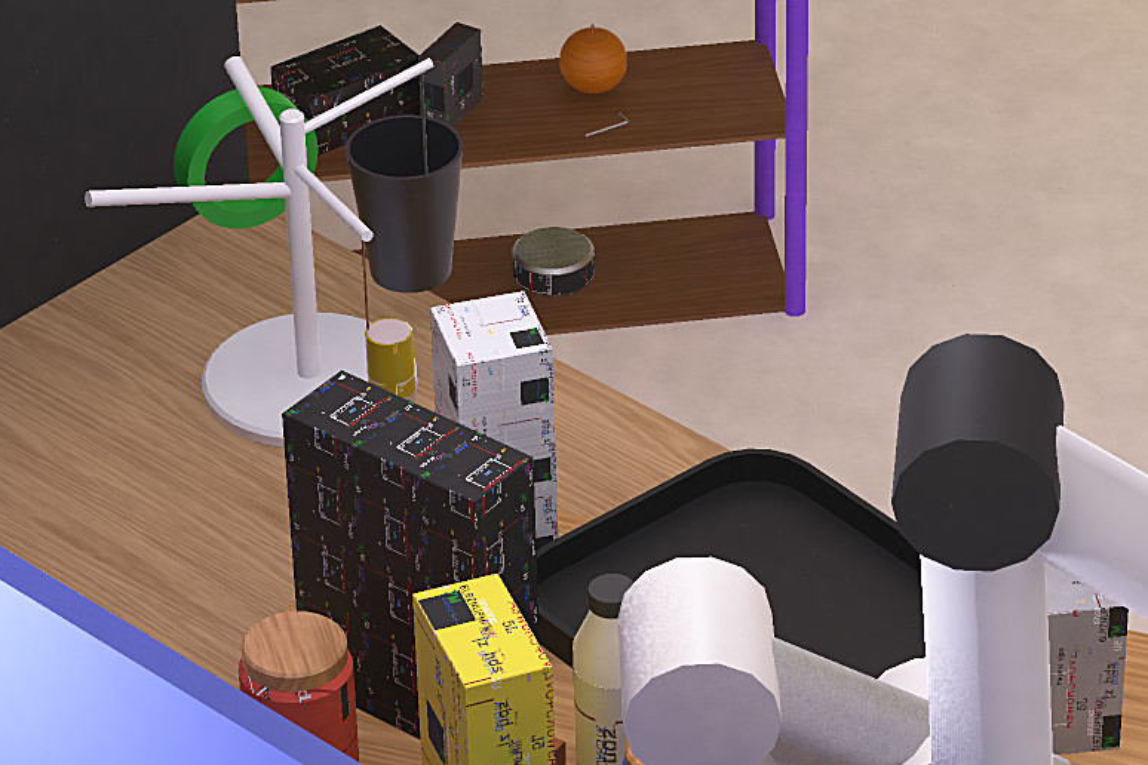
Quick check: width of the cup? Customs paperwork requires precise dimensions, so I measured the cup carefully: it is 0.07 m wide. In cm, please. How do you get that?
Actual size ≈ 7.0 cm (from the question)
No estimate is needed, so the answer is 7.0 cm.
